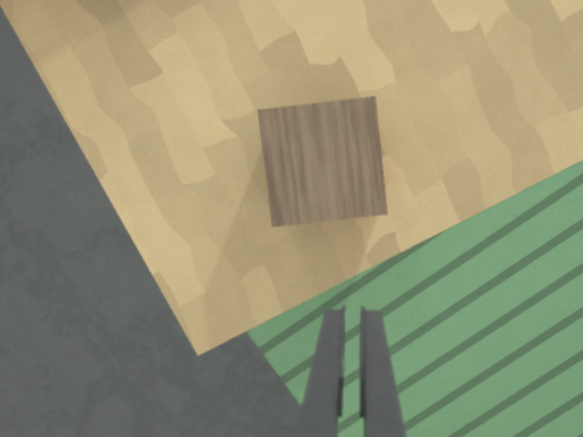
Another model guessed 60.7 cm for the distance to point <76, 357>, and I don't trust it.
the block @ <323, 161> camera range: 19.3 cm
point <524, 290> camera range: 23 cm
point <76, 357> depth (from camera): 92.5 cm
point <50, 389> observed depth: 93.4 cm
